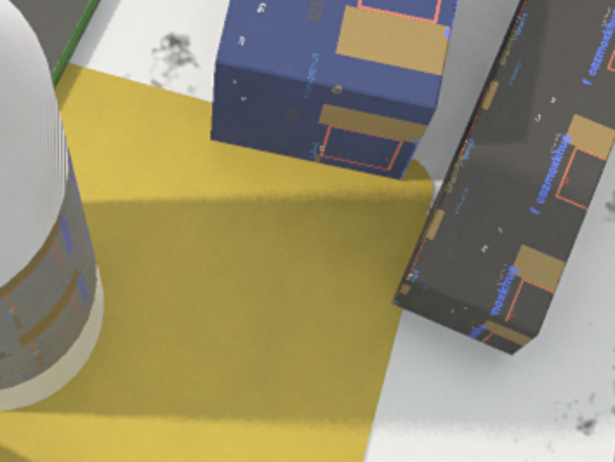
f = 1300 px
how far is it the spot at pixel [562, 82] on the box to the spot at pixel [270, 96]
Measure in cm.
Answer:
around 10.3 cm
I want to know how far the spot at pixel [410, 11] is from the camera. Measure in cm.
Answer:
around 42.3 cm
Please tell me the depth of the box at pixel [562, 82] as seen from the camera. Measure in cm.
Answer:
around 45.9 cm
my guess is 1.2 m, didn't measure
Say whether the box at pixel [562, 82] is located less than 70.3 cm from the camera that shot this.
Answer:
yes
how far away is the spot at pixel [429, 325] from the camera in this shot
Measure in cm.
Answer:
around 46.9 cm
